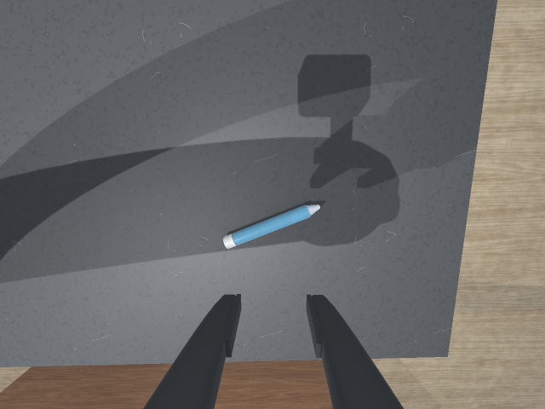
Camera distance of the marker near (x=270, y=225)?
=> Approximately 9 inches.
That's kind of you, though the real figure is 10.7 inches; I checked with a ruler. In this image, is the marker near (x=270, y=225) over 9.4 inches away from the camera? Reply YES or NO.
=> YES
